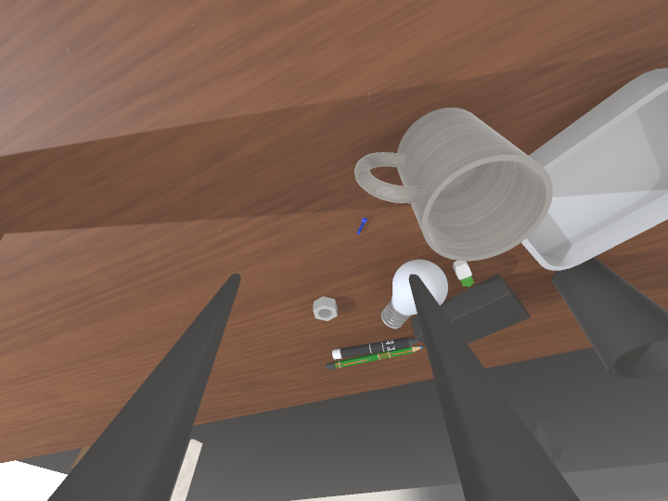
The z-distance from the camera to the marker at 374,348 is 38.8 centimeters.
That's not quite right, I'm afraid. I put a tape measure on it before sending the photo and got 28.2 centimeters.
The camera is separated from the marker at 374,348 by 28.2 centimeters.
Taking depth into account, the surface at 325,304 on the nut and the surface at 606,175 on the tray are 20.3 centimeters apart.
